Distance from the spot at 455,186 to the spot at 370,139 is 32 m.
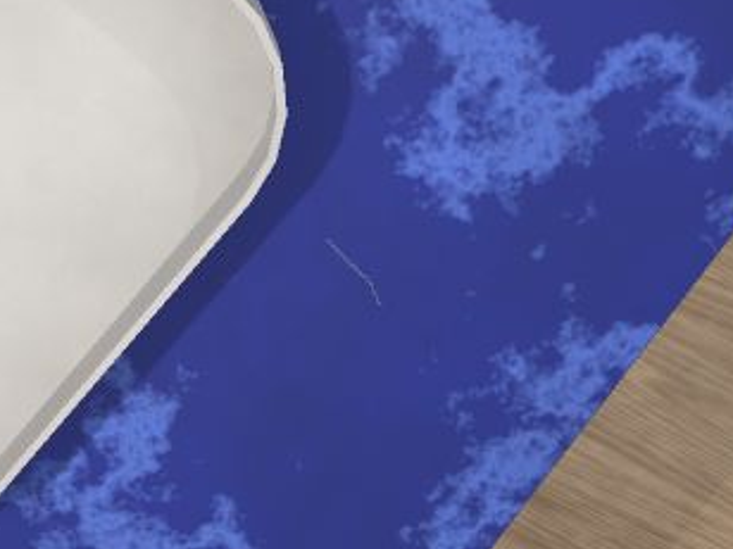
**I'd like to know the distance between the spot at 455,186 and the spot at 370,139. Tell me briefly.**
32 m can't be right. It looks like about 32 mm.

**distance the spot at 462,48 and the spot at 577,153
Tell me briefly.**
approx 51 mm

